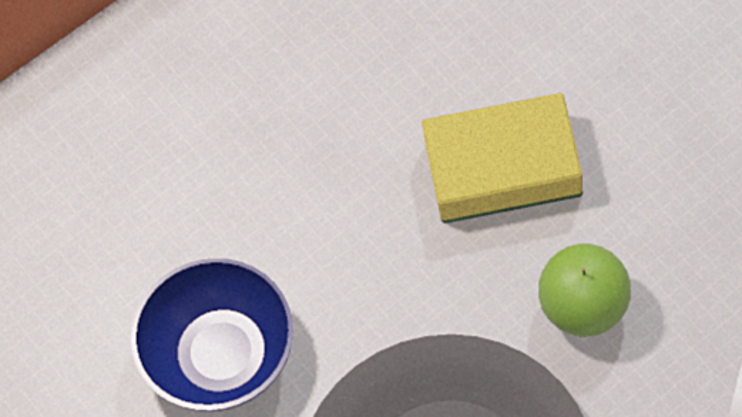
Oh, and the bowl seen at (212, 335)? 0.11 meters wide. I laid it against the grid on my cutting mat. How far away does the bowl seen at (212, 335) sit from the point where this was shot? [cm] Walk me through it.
True span ≈ 11.0 cm (your figure)
Edge pixels: (155, 390), (268, 277)
Span in the image = √((268 - 155)² + (390 - 277)²) = 160 px
Focal length ≈ 2180 px
Distance = focal length × true span / span in the image = 2180 × 11.0 / 160 = 149.9 cm
